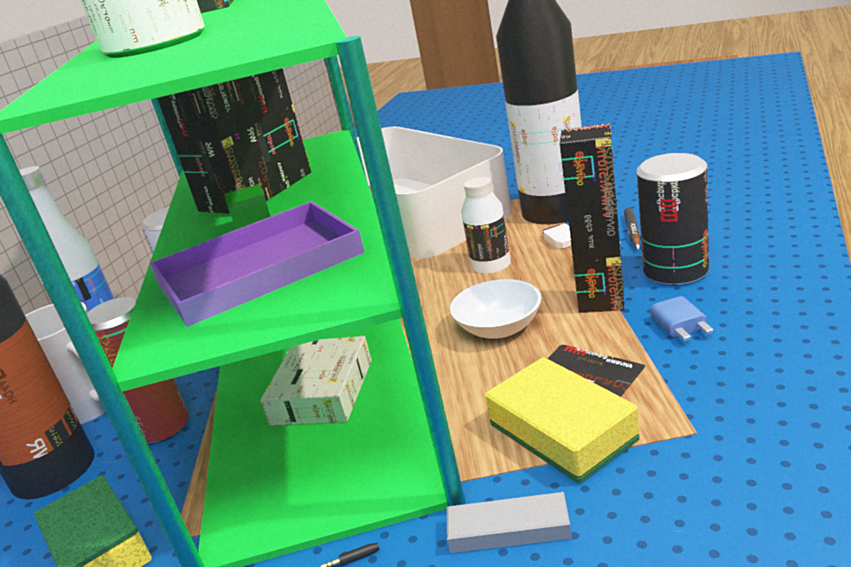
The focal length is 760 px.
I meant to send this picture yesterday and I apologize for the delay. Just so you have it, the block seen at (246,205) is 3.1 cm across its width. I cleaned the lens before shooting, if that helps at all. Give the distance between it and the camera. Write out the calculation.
Real size = 3.1 cm (your figure)
Endpoints: (229, 212), (265, 200)
Size in the image = sqrt((265 - 229)^2 + (212 - 200)^2) = 38 px
Depth = focal length * real size / size in the image = 760 * 3.1 / 38 = 62.0 cm
